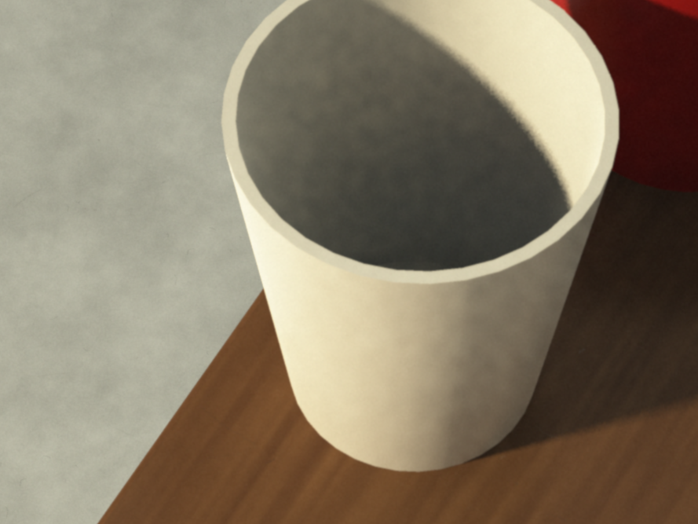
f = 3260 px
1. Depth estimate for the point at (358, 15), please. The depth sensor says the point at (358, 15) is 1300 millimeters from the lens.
1300 millimeters
